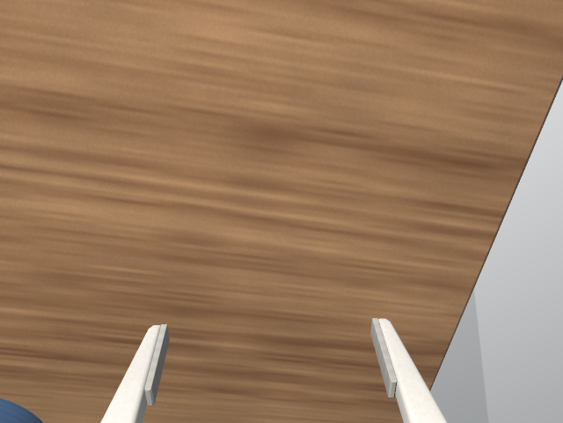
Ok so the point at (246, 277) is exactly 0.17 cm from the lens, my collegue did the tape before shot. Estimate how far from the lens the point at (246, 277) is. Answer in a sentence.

That 0.17 cm doesn't fit this picture. I'd estimate 0.175 m.

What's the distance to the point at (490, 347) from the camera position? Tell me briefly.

1.249 m, roughly.

